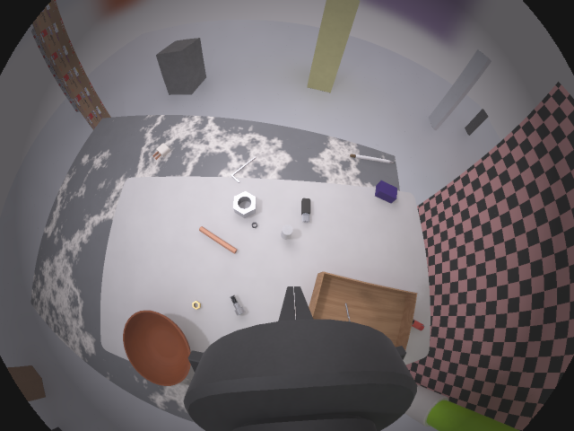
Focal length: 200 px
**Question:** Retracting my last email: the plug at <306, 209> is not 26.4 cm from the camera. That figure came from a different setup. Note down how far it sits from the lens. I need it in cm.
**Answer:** 35.4 cm.

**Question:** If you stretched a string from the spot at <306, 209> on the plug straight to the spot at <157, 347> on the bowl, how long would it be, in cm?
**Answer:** 37.4 cm.

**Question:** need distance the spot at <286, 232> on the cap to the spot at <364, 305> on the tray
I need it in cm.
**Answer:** 19.3 cm.

